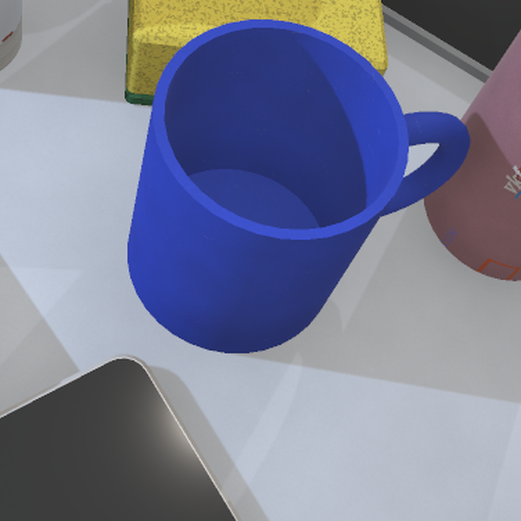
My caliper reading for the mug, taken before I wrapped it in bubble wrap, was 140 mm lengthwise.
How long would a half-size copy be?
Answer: 70 mm
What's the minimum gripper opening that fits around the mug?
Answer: about 97 mm
